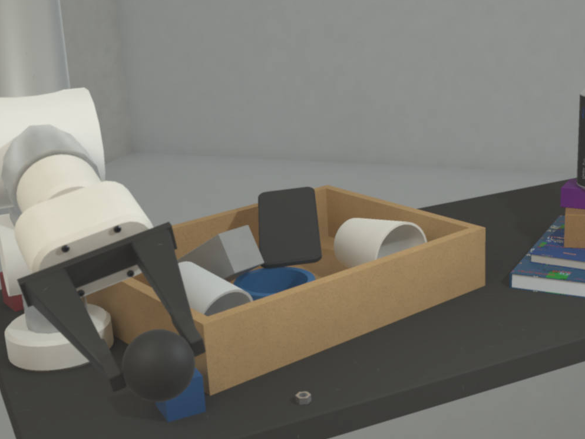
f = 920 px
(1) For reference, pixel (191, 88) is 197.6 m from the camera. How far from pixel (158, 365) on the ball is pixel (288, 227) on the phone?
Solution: about 25.2 inches
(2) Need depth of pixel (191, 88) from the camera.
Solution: 197.6 m can't be right. It looks like about 197.6 inches.
